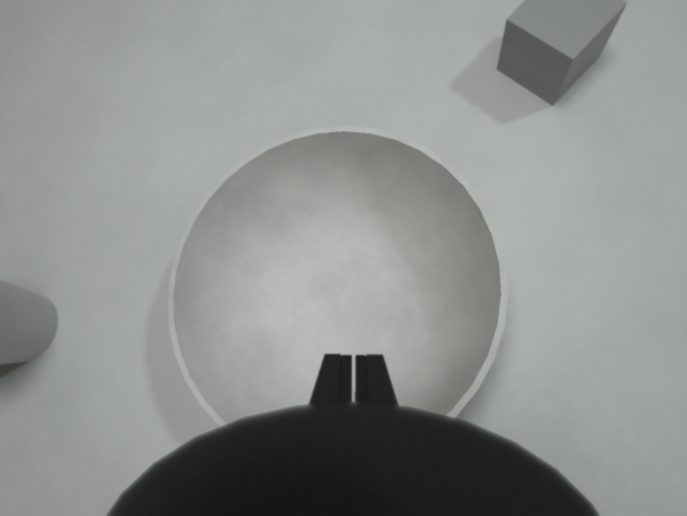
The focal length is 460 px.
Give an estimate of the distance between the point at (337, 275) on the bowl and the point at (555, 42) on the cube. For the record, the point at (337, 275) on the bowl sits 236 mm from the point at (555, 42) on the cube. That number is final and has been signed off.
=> 236 mm
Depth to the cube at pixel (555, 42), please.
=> 331 mm
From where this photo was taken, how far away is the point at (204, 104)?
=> 449 mm
